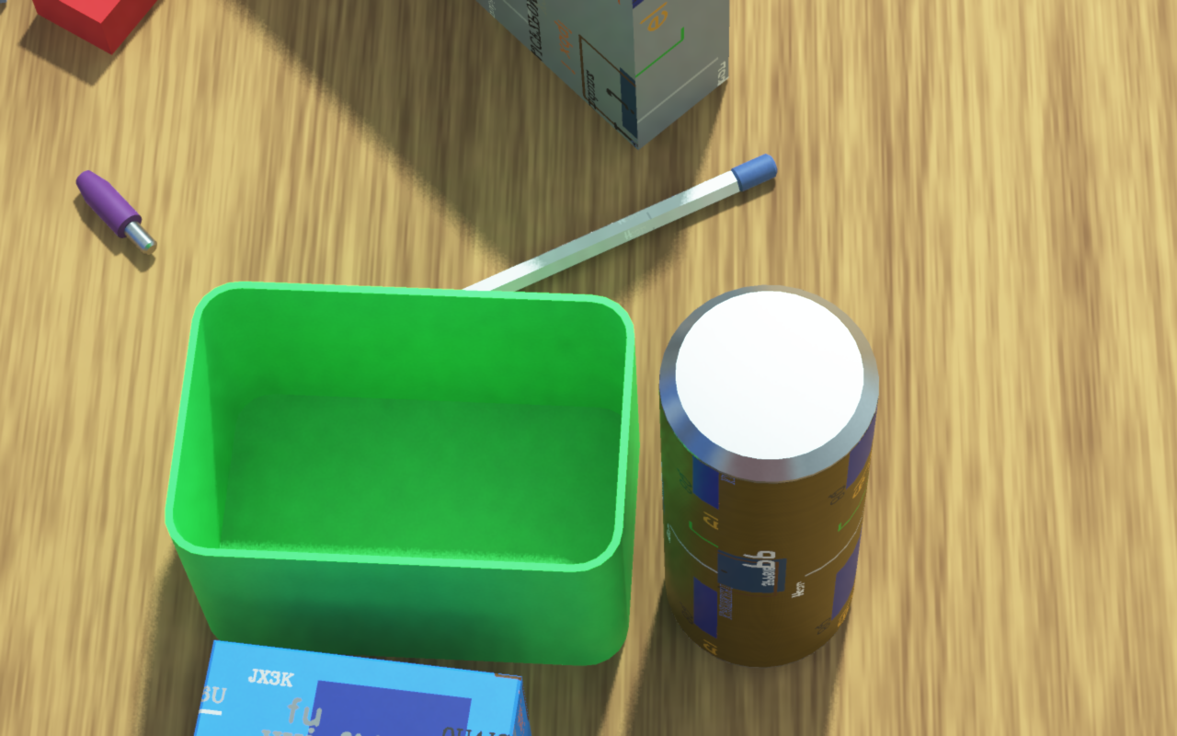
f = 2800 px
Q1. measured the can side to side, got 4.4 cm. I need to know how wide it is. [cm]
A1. 4.4 centimetres

